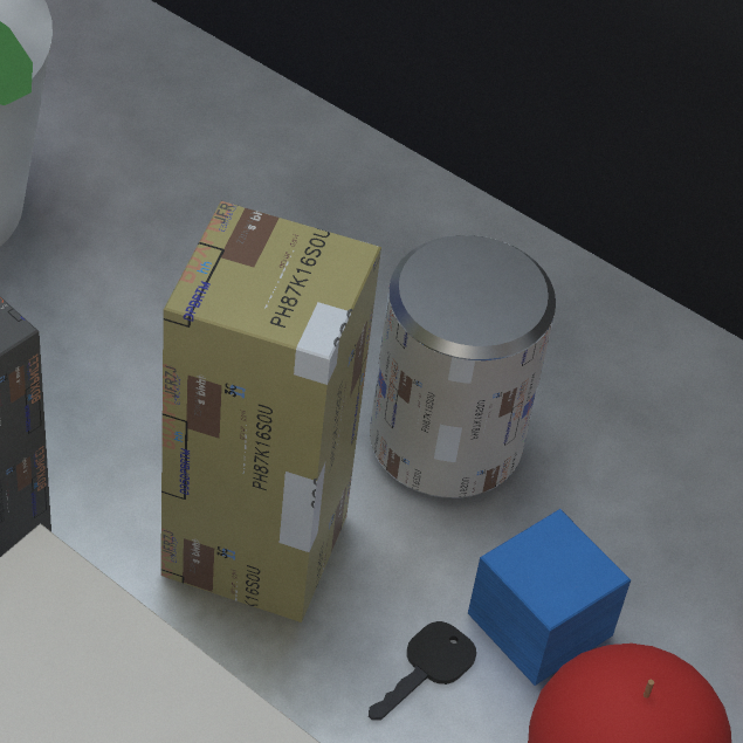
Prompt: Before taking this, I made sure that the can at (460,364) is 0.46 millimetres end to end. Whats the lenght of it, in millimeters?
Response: That 0.46 millimetres doesn't fit this picture. I'd estimate 126 millimetres.

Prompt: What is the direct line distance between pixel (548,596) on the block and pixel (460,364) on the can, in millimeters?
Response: Roughly 107 millimetres.

